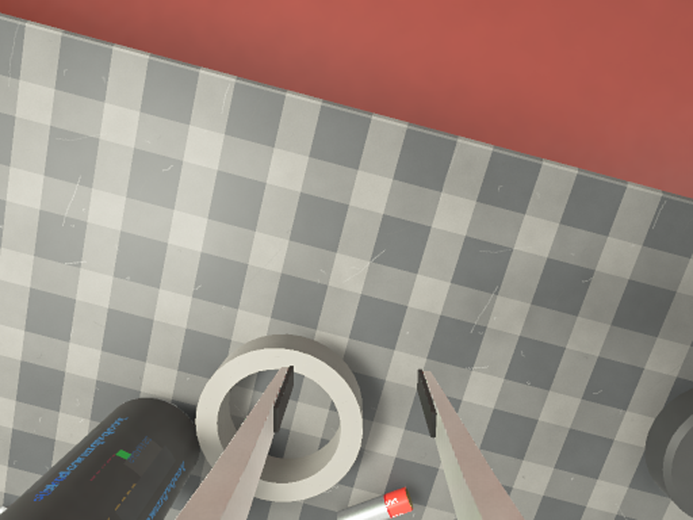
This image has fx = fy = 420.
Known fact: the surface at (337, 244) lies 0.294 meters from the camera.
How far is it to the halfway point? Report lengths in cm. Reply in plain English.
That would be 14.7 centimetres.
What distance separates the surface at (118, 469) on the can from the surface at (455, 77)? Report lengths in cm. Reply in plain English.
104.7 centimetres
